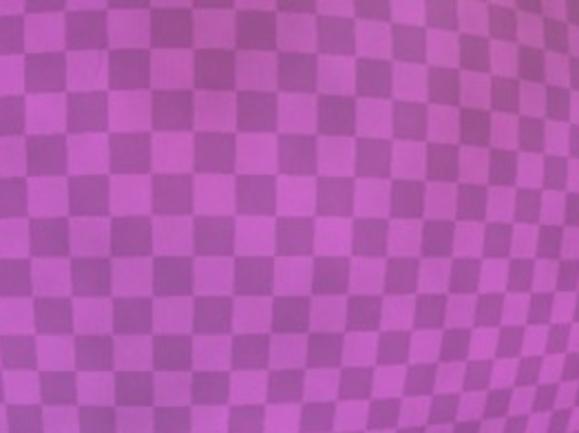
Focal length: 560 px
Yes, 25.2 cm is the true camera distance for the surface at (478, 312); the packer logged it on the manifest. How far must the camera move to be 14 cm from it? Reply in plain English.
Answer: That would be 11.2 cm.
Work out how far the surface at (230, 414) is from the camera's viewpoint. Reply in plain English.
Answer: It's 23 cm away.
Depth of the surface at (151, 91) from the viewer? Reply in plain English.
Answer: That's 20.6 cm.
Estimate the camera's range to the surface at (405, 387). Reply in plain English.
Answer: Depth: 24.8 cm.
